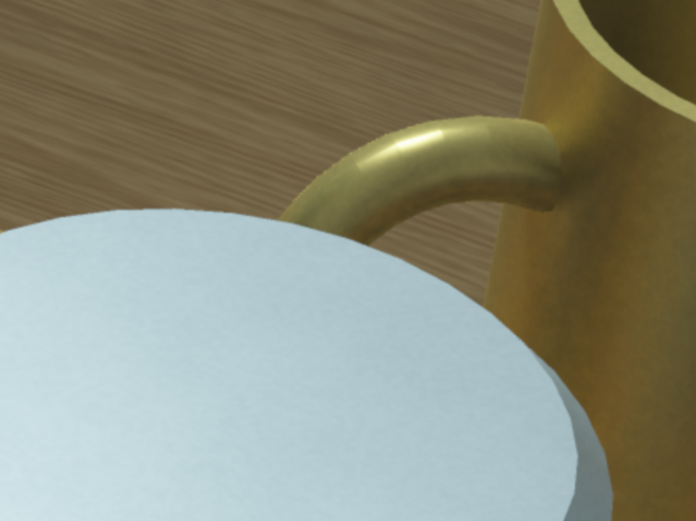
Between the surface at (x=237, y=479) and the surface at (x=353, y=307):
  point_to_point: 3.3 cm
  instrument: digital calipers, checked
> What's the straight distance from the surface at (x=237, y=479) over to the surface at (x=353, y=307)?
3.3 cm
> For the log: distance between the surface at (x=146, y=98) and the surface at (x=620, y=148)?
about 188.8 cm
